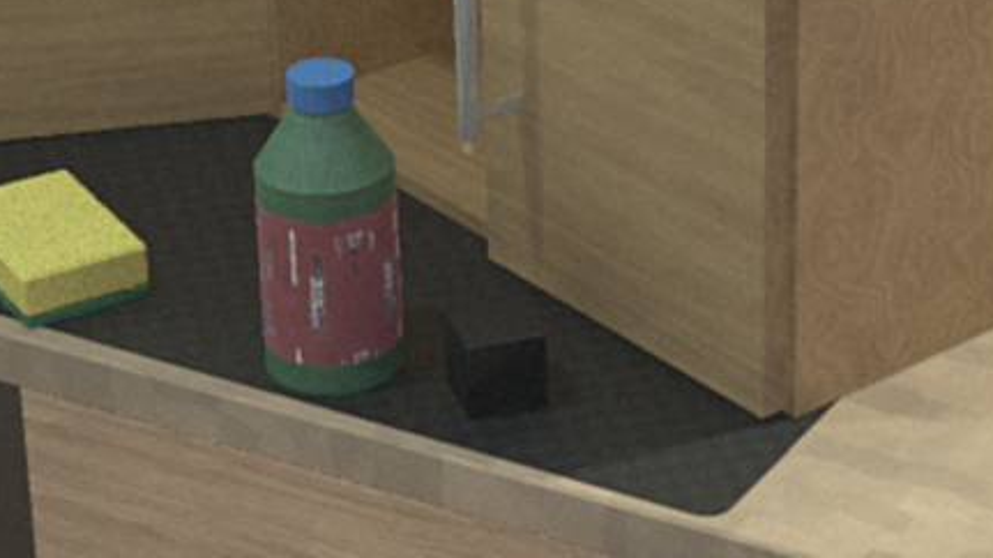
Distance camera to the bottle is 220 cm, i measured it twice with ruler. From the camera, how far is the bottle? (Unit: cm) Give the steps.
Depth = 220.0 cm, as given
So the depth is 220.0 cm.
